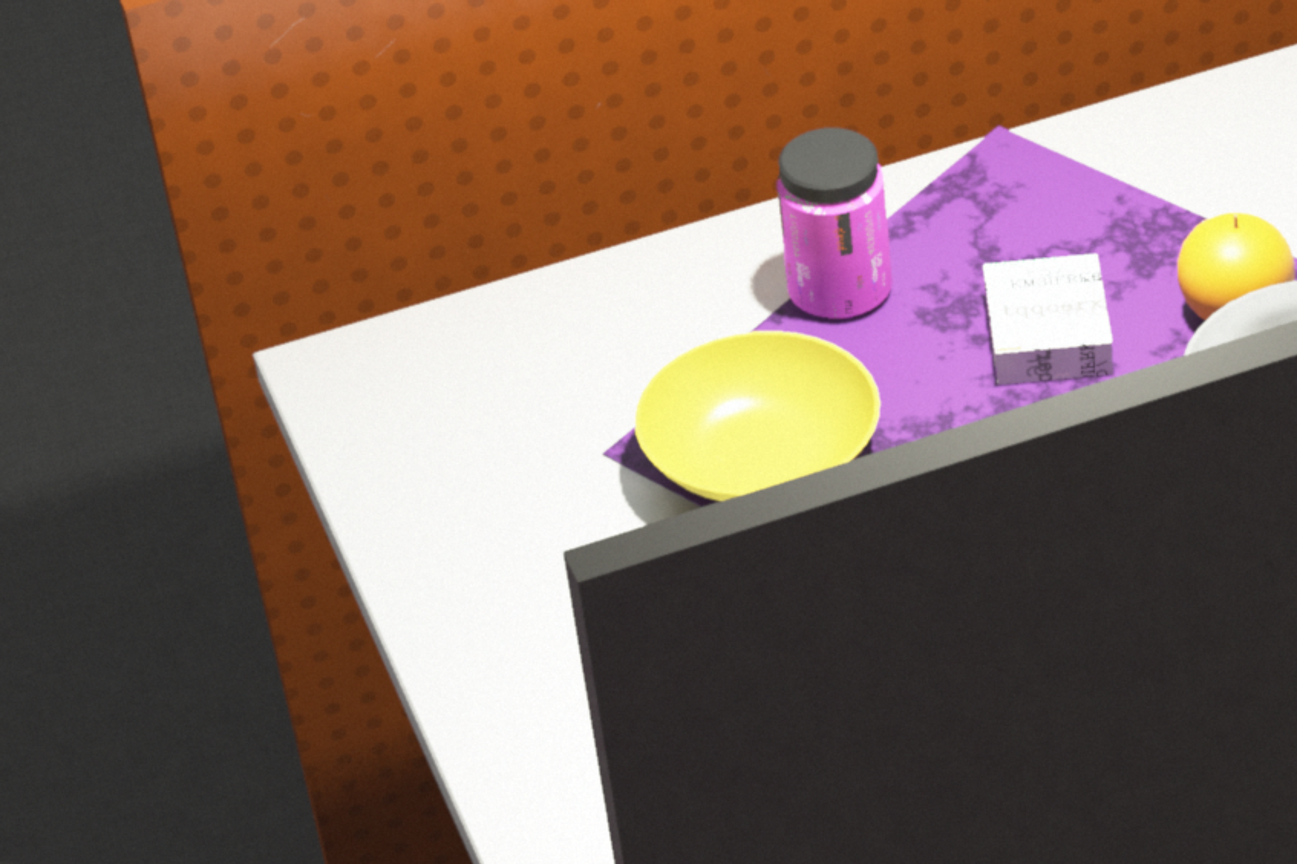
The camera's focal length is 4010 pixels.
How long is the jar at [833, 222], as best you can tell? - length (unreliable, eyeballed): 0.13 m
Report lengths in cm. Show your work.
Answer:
Distance from the camera ≈ 260.4 cm
Edges: (825, 130), (843, 317)
Size in the image = √((843 − 825)² + (317 − 130)²) = 188 px
Real size = distance from the camera × size in the image ÷ focal length = 260.4 × 188 ÷ 4010 = 12.2 cm
